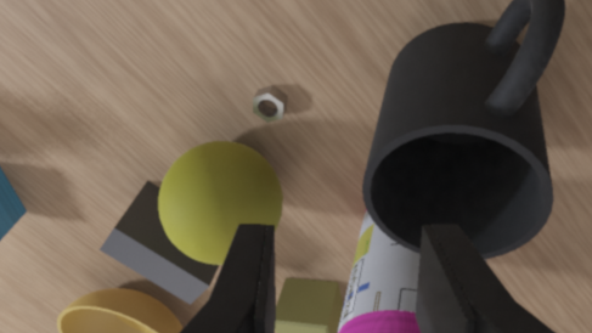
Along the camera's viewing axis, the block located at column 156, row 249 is 12.7 inches out.
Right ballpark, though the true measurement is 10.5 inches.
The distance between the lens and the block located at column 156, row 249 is 10.5 inches.
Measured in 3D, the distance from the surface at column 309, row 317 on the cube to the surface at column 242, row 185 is 4 inches.
